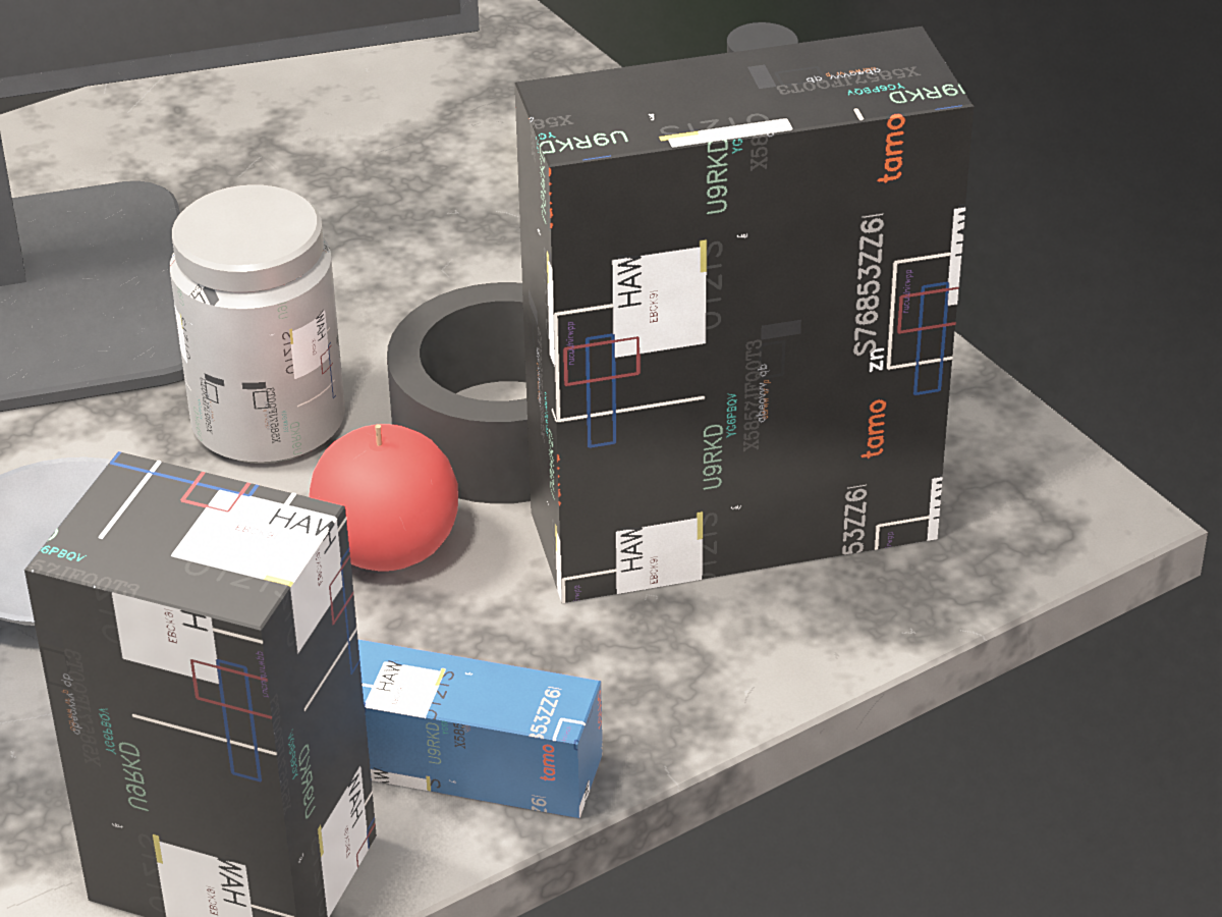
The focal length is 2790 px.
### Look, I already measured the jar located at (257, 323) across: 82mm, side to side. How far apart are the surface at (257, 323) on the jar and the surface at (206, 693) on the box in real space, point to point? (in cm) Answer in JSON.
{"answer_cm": 33.3}

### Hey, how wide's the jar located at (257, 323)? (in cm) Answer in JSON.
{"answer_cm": 8.2}

